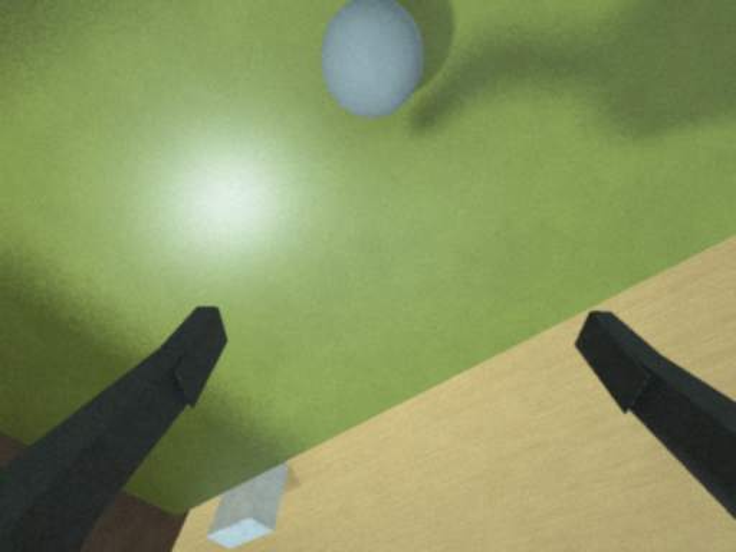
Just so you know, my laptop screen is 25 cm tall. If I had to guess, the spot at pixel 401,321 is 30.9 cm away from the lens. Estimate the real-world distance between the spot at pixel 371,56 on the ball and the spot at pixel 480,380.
125.7 cm

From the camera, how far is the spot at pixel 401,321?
23.7 cm

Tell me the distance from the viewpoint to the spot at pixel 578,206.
19 cm

